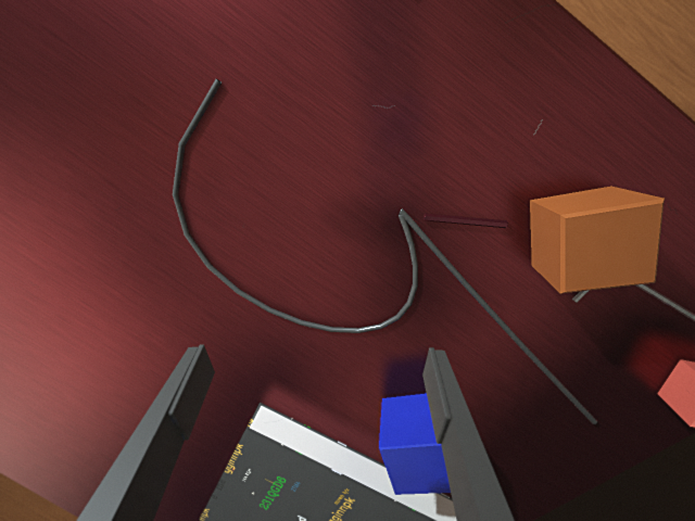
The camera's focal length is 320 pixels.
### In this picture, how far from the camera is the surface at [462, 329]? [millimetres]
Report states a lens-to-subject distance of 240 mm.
240 mm.

